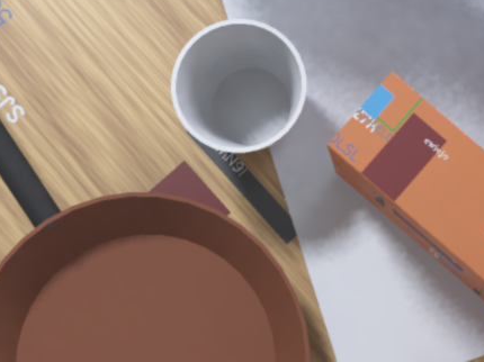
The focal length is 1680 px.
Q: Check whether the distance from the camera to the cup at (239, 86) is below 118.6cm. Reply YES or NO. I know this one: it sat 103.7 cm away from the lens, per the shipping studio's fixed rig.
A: YES
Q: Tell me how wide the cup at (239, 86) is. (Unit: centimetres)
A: About 7.6cm
